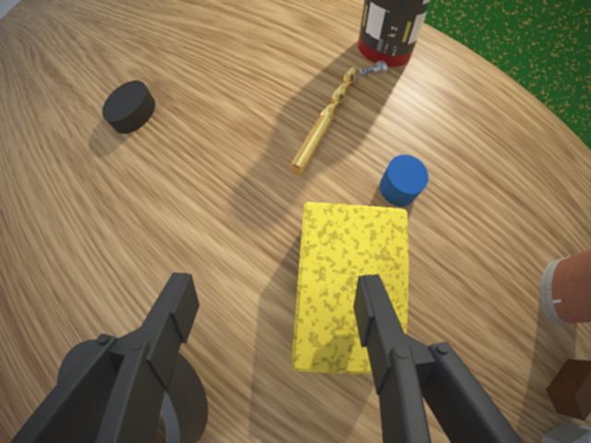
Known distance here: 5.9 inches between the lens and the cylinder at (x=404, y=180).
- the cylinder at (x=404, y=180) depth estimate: 5.9 inches.
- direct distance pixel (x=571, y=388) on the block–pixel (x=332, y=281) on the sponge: 7 inches.
